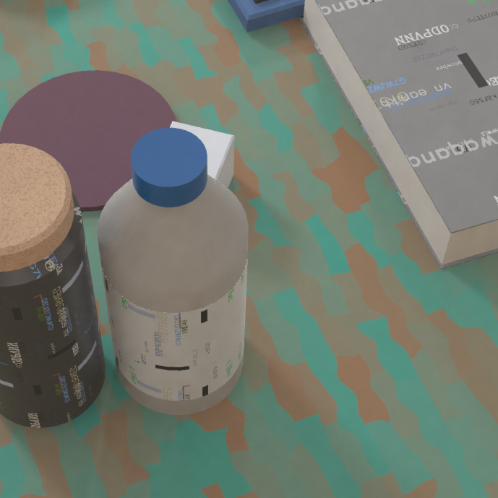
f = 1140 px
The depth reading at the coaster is 26 inches.
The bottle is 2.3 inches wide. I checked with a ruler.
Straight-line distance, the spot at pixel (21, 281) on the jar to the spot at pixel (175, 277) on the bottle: 2.3 inches.
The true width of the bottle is 2.3 inches.
